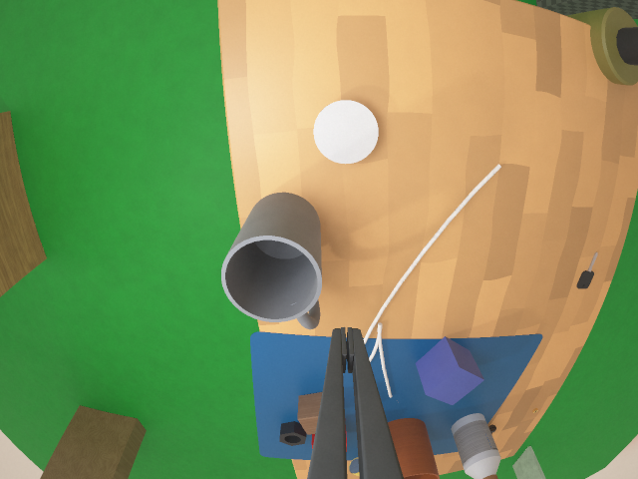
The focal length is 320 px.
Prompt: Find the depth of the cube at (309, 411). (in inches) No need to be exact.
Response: 14

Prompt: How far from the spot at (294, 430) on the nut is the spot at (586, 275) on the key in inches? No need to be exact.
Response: 18

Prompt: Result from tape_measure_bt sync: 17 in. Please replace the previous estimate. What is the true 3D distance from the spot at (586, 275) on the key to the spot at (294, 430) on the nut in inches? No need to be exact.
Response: 17

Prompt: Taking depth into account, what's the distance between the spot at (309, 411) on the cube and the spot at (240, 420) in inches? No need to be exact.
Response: 51

